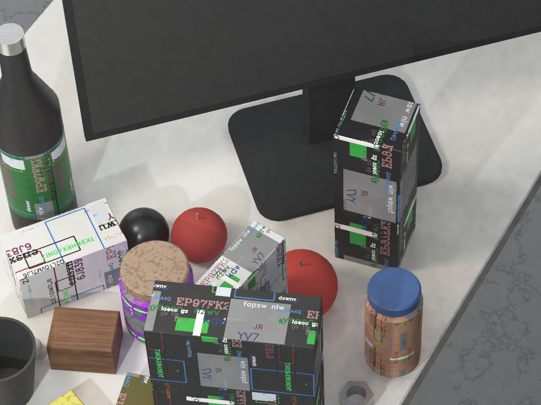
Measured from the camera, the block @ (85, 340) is 2.1 m away.
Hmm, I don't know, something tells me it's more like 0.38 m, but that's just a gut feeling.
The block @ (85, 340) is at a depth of 2.1 m.
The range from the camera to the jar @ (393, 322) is 2.03 m.
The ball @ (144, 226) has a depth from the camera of 2.18 m.
